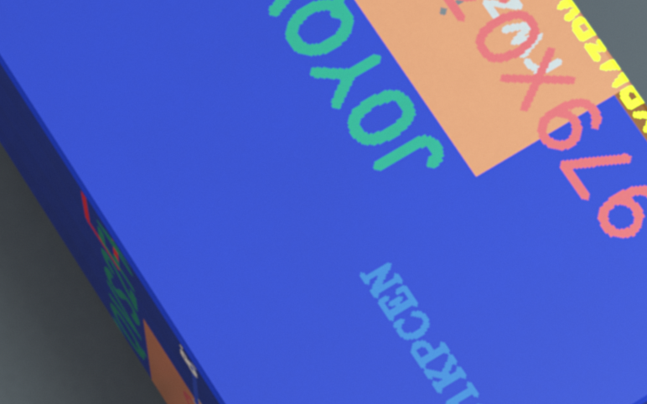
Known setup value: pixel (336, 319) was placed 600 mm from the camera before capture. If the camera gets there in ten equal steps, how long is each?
60 mm
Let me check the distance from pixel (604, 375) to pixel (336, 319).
about 47 mm
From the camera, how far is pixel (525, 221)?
about 606 mm
